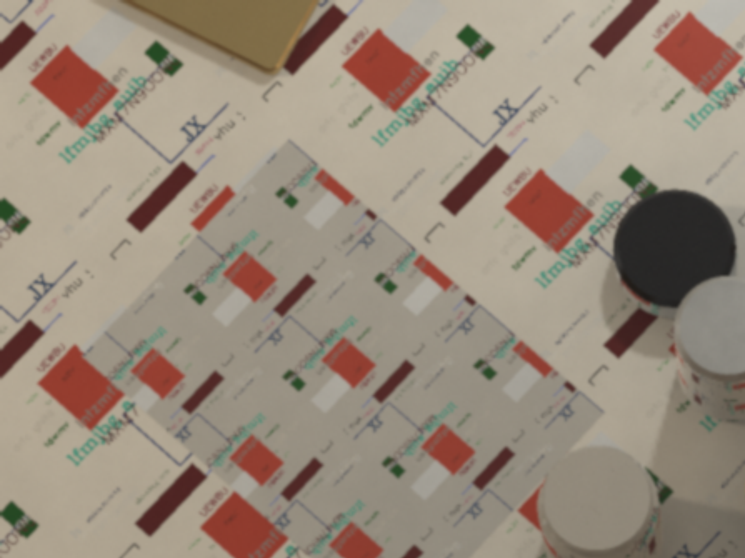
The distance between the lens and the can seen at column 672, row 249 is 4.2 meters.
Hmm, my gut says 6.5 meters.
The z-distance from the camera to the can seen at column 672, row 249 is 4.2 meters.
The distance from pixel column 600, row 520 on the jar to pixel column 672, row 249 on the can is 0.2 meters.
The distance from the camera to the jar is 4.1 meters.
